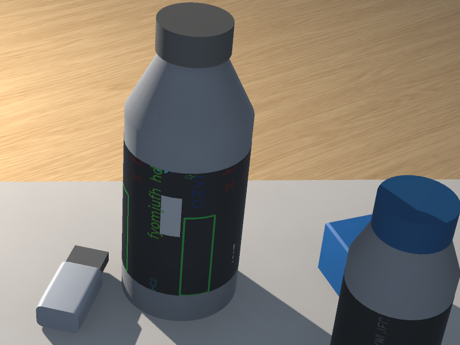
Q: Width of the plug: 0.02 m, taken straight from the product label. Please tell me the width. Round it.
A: 0.02 m
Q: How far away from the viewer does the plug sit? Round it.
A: 0.4 m
